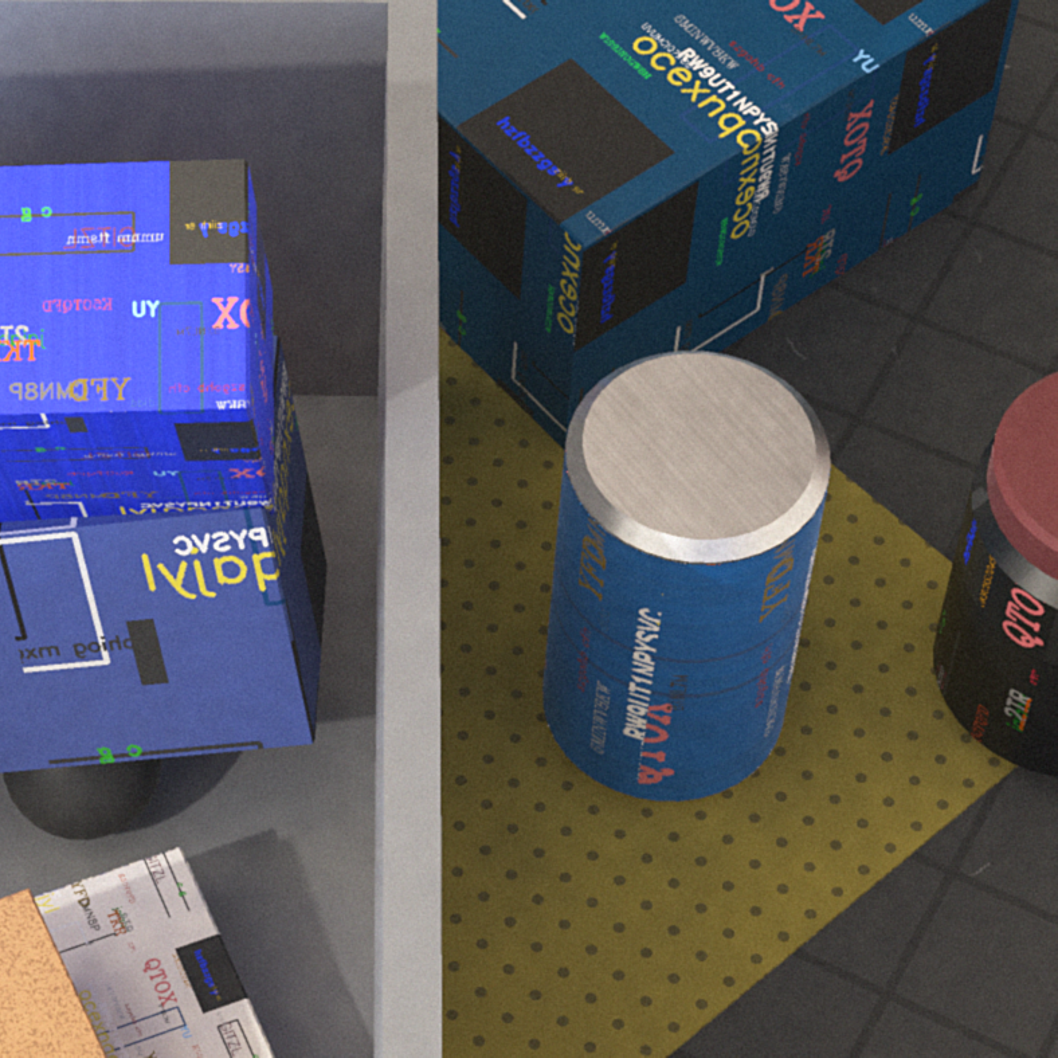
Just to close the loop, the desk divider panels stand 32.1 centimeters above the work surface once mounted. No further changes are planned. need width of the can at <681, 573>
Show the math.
Distance ≈ 97.3 cm
Edges: (555, 555), (806, 597)
Span in pixels = √((806 − 555)² + (597 − 555)²) = 254 px
Focal length ≈ 3810 px
Actual span = distance × span in pixels / focal length = 97.3 × 254 / 3810 = 6.5 cm
